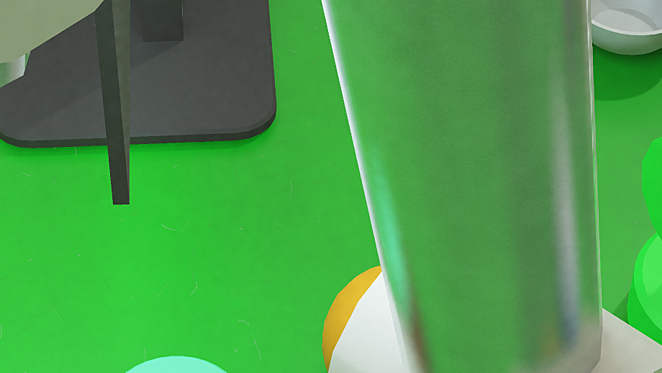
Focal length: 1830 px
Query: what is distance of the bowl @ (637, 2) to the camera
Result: 46.3 inches
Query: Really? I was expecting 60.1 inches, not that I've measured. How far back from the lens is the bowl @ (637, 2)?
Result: 46.3 inches
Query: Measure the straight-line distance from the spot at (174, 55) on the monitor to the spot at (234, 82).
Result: 1.8 inches
